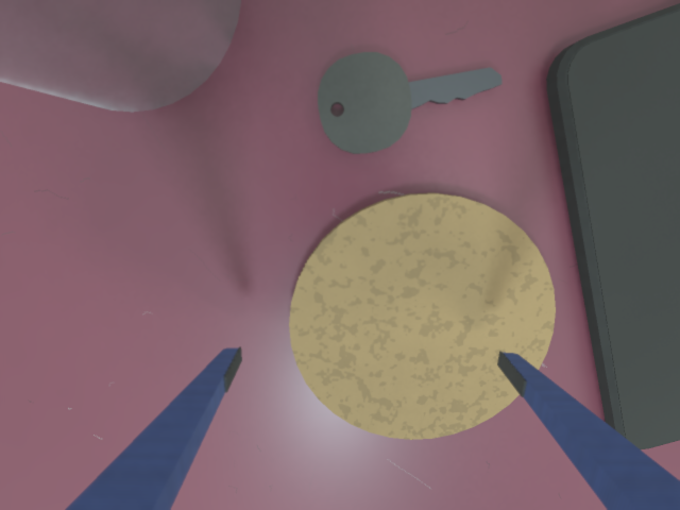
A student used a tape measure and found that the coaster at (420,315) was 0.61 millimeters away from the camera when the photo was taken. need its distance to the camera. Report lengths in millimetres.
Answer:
0.61 millimeters can't be right. It looks like about 116 millimeters.
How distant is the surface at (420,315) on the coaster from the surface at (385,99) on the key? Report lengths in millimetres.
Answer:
around 69 millimeters
